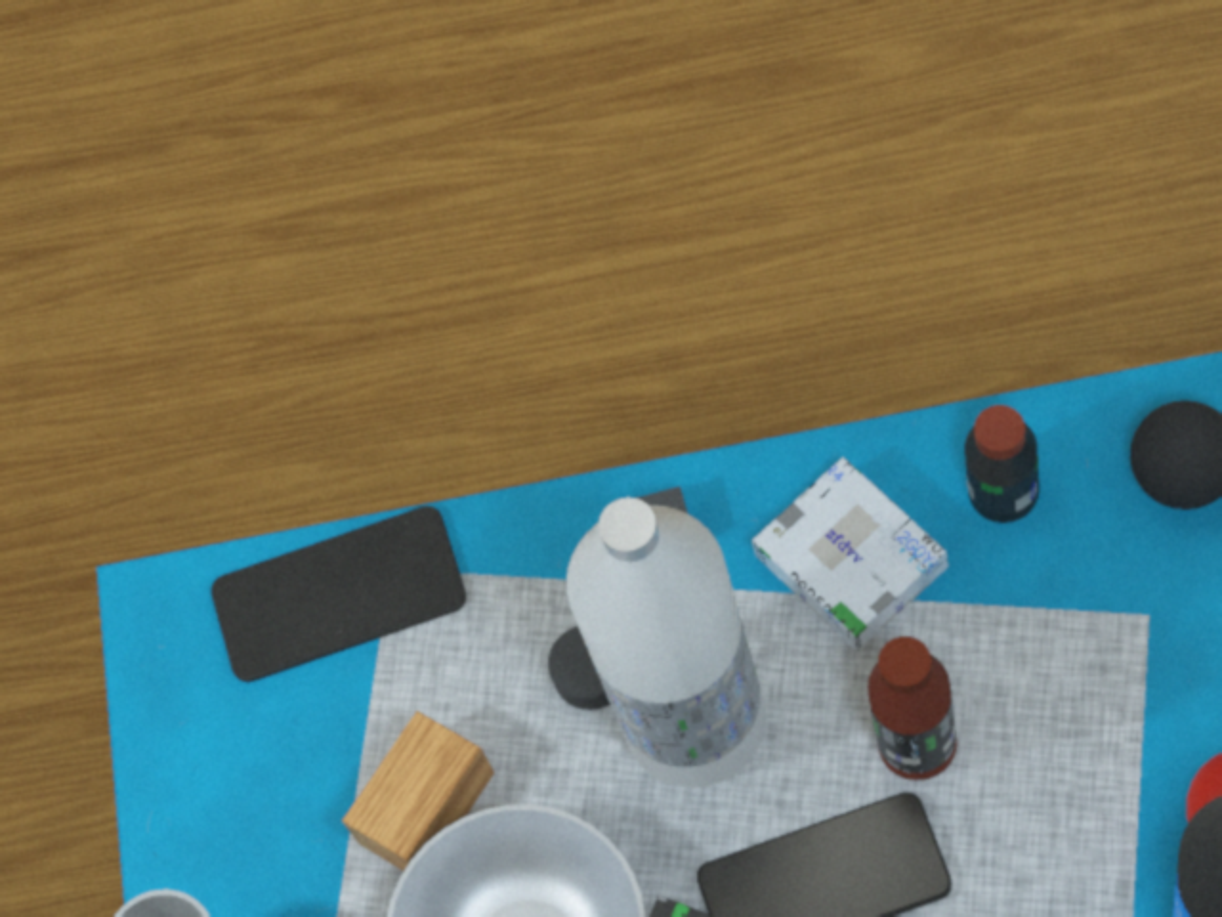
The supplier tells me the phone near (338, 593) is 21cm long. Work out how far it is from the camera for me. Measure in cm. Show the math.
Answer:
True size ≈ 21.0 cm (from the question)
Edges: (221, 633), (452, 554)
Size in the image = √((452 - 221)² + (633 - 554)²) = 244 px
Focal length ≈ 3170 px
Distance = focal length · true size / size in the image = 3170 · 21.0 / 244 = 272.8 cm
